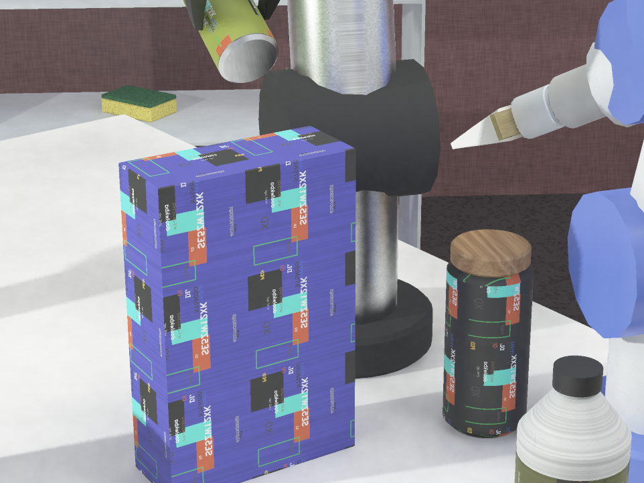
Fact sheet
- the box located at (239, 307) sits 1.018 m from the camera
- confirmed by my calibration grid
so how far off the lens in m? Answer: 1.018 m
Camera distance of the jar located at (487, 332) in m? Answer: approximately 1.085 m
